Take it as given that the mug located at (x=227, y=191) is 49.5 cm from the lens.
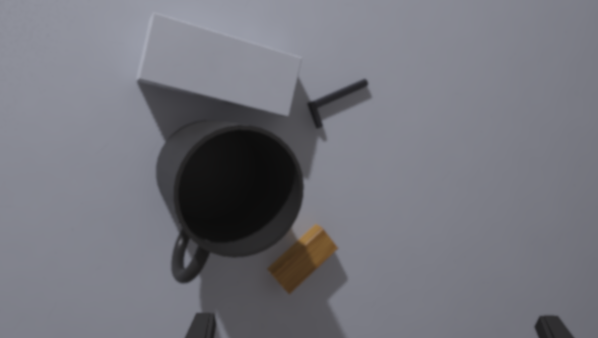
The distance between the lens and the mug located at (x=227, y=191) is 49.5 cm.
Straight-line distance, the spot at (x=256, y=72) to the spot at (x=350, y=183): 16.6 cm.
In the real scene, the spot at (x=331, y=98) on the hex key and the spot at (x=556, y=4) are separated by 33.4 cm, point to point.
